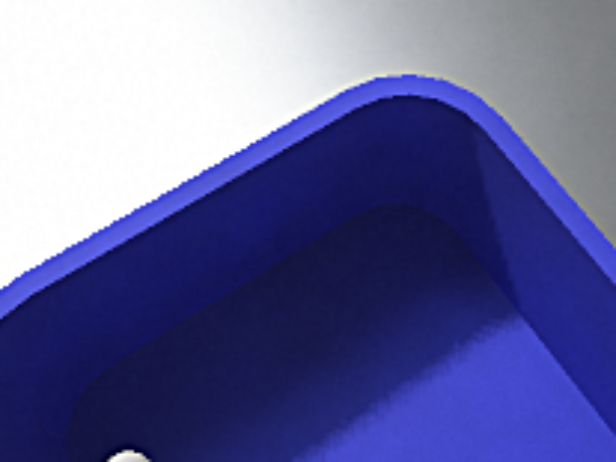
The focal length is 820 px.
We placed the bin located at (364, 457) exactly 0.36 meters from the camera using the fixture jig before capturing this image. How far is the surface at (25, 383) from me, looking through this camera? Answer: That's 0.324 meters.
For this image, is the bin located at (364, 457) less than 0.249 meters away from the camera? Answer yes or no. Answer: no
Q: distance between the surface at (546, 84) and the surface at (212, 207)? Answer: I get 0.217 meters.
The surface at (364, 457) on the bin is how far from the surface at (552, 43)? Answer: 0.247 meters
